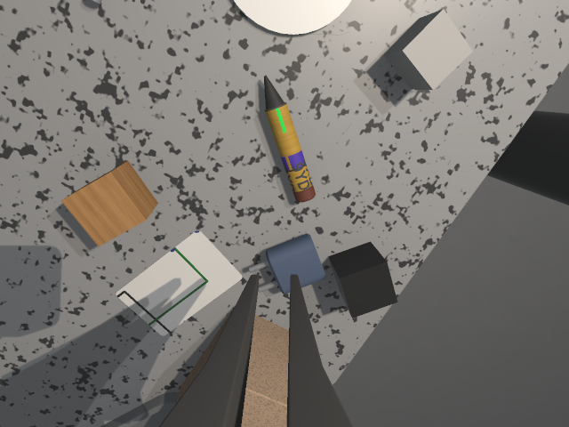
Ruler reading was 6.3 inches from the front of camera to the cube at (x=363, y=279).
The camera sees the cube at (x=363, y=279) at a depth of 6.3 inches.
